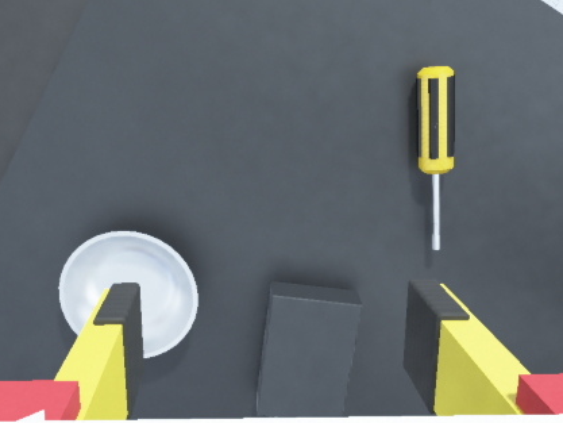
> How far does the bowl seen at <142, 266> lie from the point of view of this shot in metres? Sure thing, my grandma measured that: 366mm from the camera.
0.366 m
